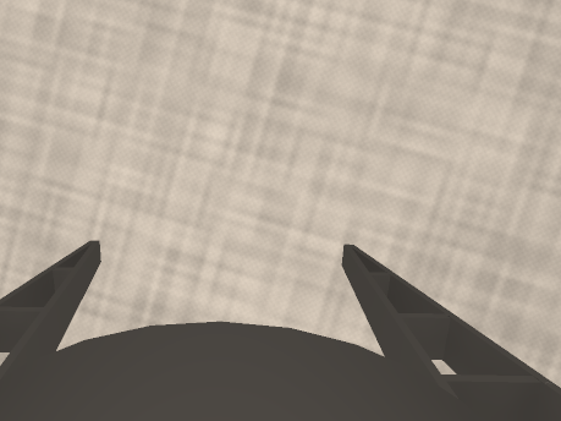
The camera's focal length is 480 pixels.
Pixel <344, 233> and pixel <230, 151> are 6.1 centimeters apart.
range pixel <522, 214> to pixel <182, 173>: 14.5 centimeters
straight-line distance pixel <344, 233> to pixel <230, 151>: 6.1 centimeters
